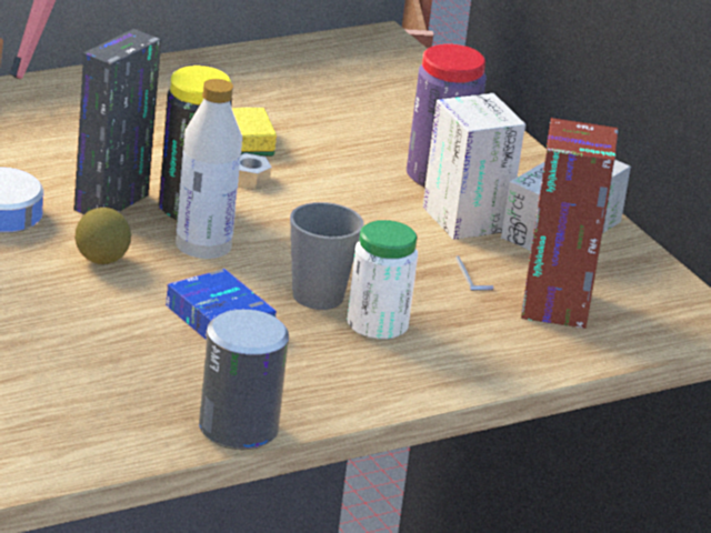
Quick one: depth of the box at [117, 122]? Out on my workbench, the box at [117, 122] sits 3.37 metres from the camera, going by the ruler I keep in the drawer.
3.37 metres
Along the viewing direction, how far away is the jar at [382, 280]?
3.21 metres
